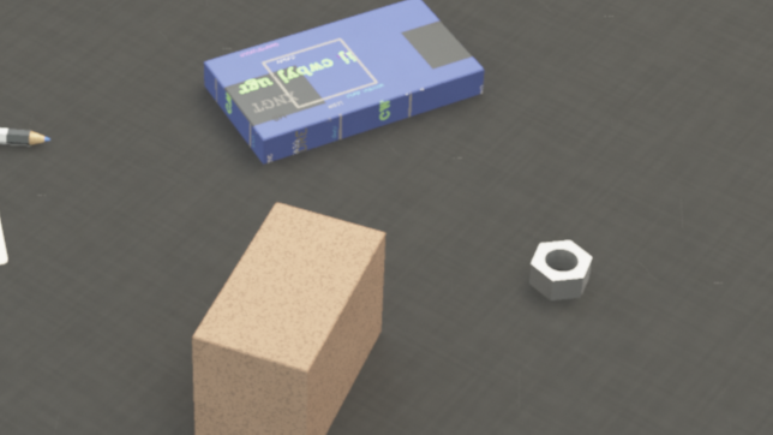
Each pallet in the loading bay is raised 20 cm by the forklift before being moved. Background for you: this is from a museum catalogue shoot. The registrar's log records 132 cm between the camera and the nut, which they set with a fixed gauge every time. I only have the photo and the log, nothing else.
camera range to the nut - 132 cm.
